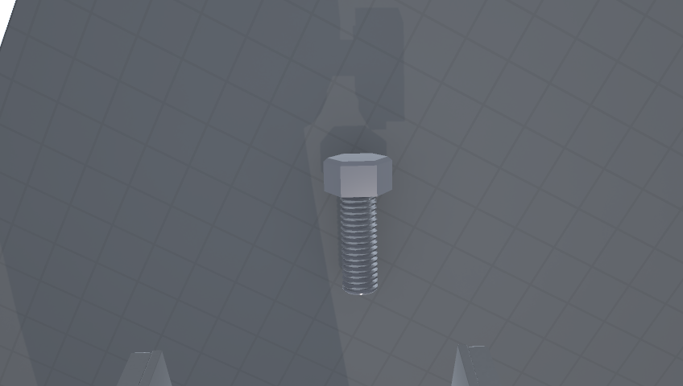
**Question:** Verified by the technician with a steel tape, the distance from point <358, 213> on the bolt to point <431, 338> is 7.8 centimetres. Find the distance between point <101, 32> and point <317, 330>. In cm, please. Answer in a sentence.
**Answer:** It comes to 16.2 centimetres.

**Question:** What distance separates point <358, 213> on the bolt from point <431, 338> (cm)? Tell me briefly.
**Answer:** From what you told me, 7.8 centimetres.

